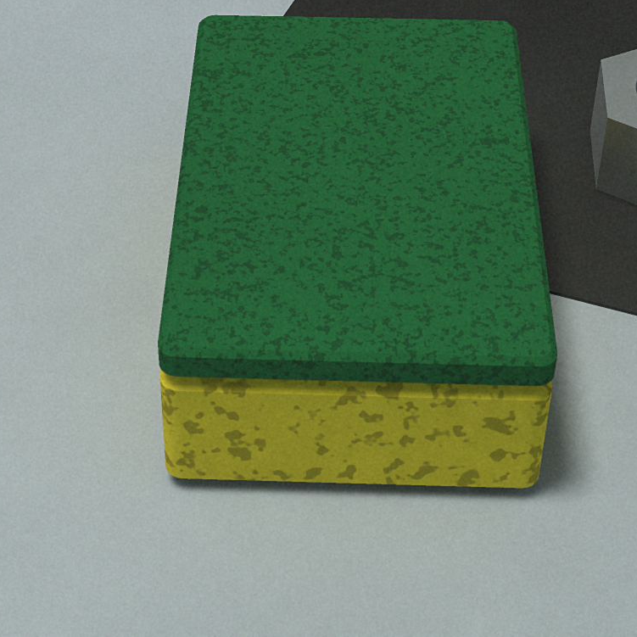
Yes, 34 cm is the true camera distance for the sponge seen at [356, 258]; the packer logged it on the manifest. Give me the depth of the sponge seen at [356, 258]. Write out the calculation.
Distance from the camera ≈ 34.0 cm, as given
So the depth is 34.0 cm.
